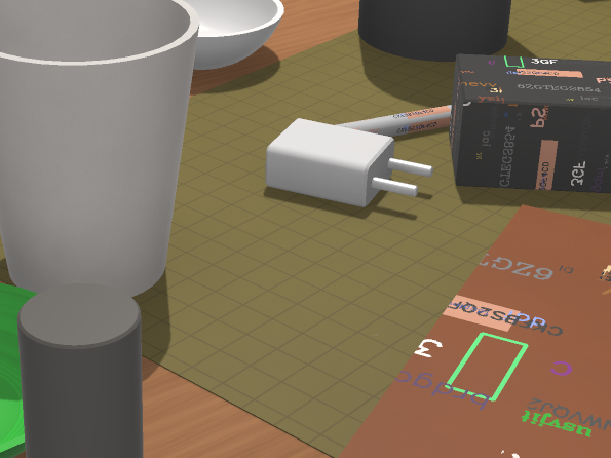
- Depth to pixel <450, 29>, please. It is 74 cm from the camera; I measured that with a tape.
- 74 cm
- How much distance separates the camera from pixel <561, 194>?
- ~61.5 cm
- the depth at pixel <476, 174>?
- ~61.5 cm
